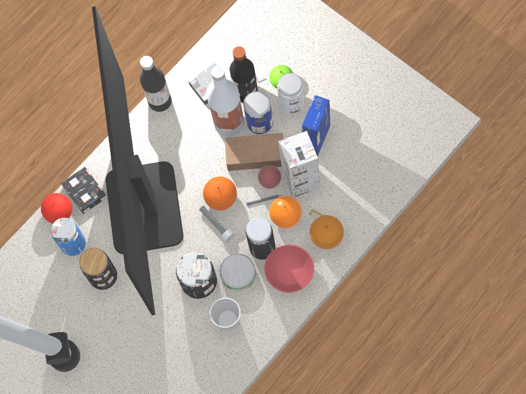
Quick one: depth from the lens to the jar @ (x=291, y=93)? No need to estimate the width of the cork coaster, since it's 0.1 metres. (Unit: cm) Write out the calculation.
Actual size ≈ 6.0 cm
Edges: (278, 94), (303, 92)
Apparent size = √((303 − 278)² + (94 − 92)²) = 25 px
Focal length ≈ 1270 px
Distance = focal length × actual size ÷ apparent size = 1270 × 6.0 ÷ 25 = 304.8 cm
